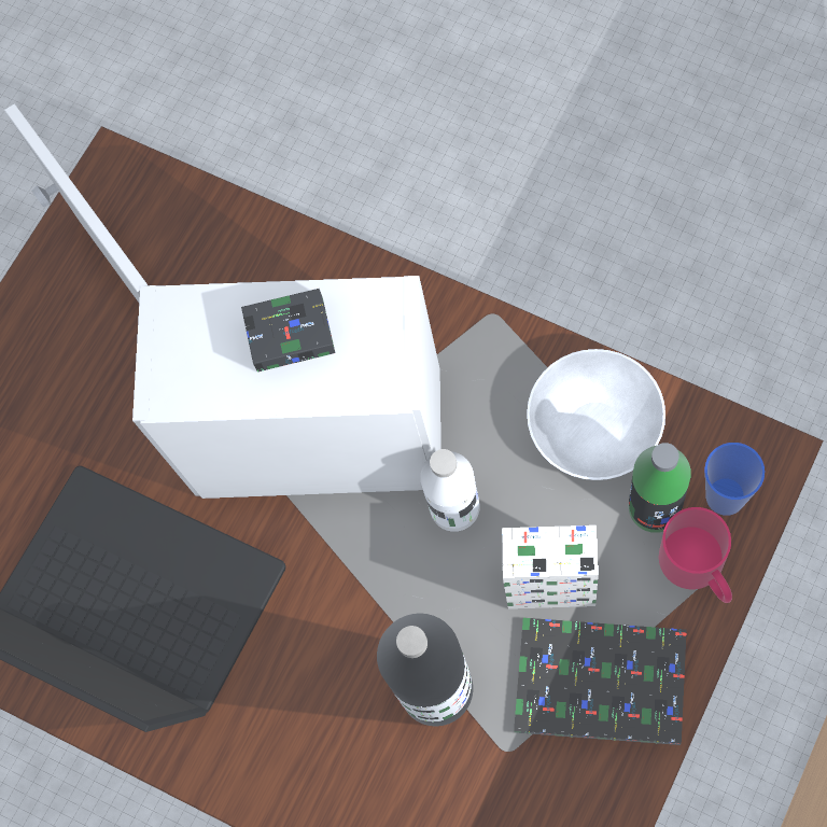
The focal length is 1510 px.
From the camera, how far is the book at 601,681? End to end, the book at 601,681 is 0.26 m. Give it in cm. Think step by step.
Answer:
True span = 26.0 cm (from the question)
Endpoints: (517, 675), (683, 687)
Apparent span = sqrt((683 - 517)^2 + (687 - 675)^2) = 166 px
Depth = focal length * true span / apparent span = 1510 * 26.0 / 166 = 236.5 cm
